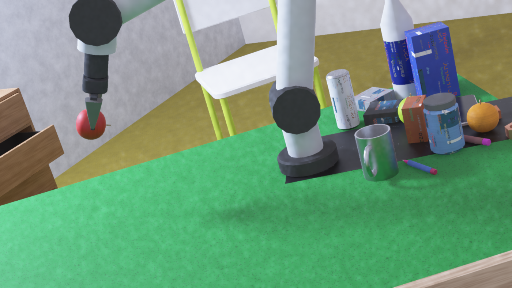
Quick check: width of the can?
It measures about 5 centimeters.
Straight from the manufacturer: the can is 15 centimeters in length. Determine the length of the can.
It's 15 centimeters long.
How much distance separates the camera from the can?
The camera is 192 centimeters from the can.
